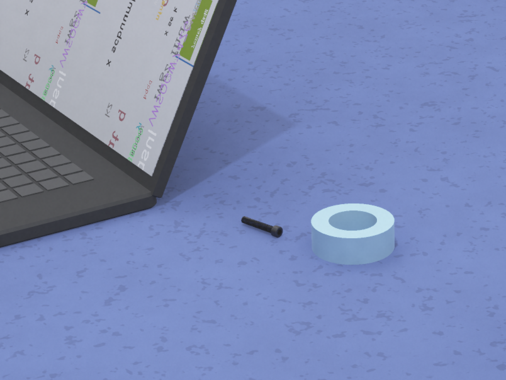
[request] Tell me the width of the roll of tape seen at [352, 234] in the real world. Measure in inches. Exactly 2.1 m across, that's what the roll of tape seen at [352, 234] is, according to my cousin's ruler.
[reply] I think there's been a mix-up: it looks like 2.1 inches, not 2.1 m.
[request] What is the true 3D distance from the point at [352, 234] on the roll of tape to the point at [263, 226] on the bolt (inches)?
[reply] approx 3 inches
